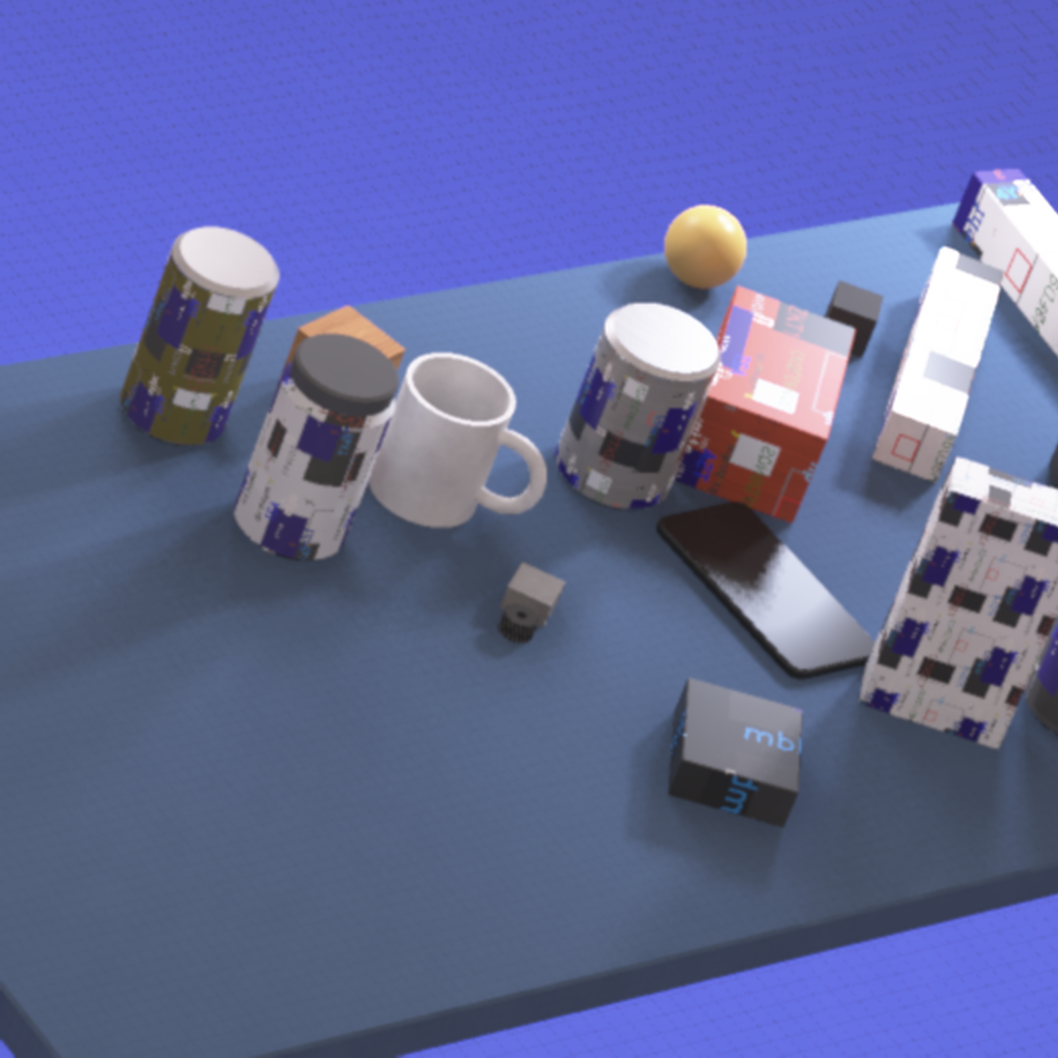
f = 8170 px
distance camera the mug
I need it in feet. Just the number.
16
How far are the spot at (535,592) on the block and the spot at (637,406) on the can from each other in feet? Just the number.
0.5
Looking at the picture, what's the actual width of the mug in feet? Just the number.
0.3
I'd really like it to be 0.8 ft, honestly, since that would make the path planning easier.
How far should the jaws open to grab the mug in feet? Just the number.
0.3
